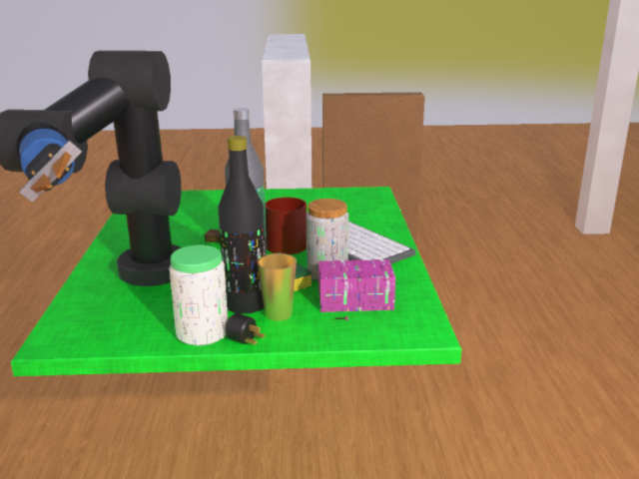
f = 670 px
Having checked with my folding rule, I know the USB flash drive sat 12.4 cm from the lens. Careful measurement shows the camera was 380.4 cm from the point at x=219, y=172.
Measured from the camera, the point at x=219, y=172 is 380.4 cm away.
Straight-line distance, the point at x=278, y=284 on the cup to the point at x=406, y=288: 22.7 cm.
